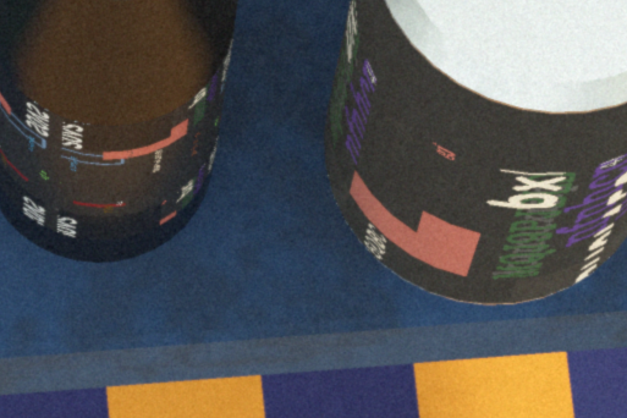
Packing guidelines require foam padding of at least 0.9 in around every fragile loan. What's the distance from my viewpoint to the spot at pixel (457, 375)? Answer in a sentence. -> It's roughly 67.7 in from the lens.
